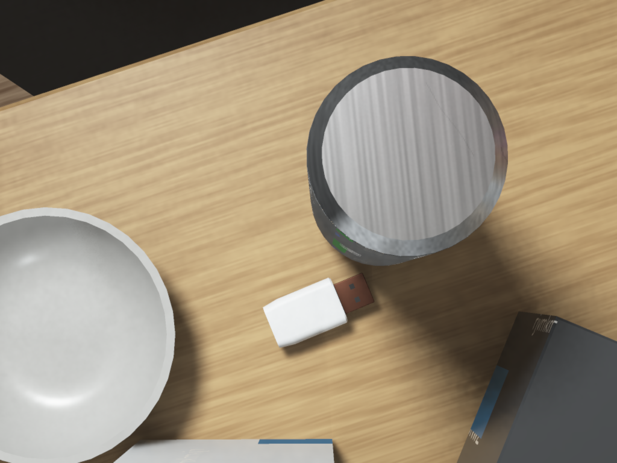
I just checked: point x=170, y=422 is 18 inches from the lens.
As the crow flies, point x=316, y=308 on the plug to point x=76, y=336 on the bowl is 4 inches.
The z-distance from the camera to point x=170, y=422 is 18 inches.
